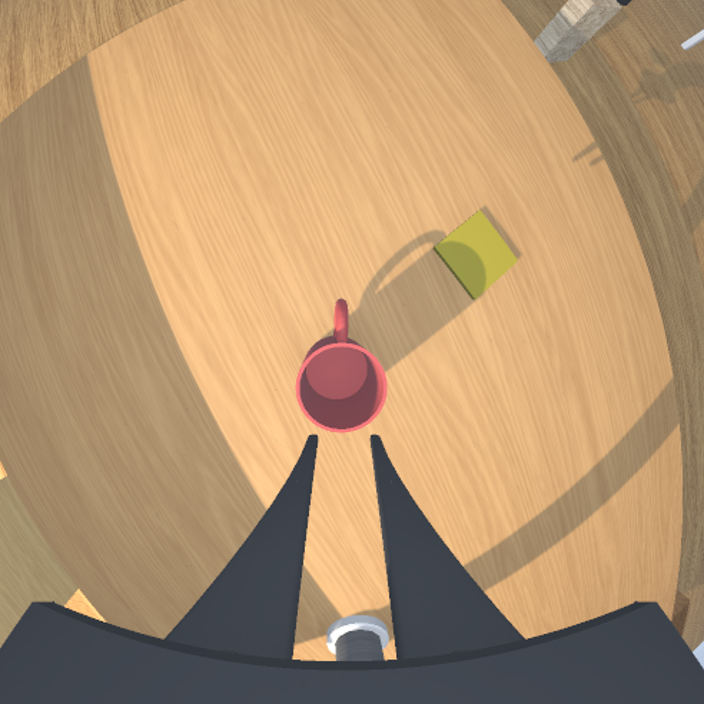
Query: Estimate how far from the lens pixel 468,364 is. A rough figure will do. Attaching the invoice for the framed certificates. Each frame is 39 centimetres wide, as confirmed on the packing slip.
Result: 42 centimetres
